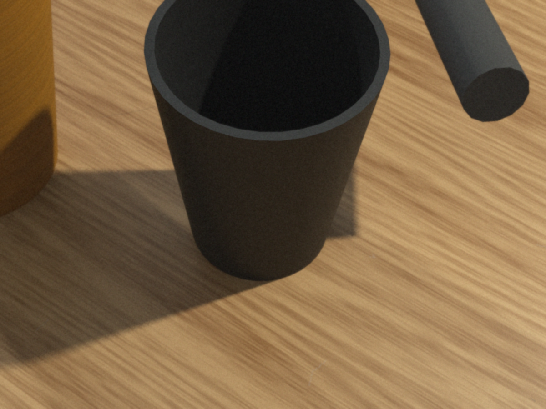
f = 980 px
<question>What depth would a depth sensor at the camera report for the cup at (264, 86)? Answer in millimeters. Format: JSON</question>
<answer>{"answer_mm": 339}</answer>
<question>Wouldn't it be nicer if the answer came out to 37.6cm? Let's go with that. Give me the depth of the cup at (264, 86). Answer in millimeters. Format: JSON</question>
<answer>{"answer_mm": 339}</answer>
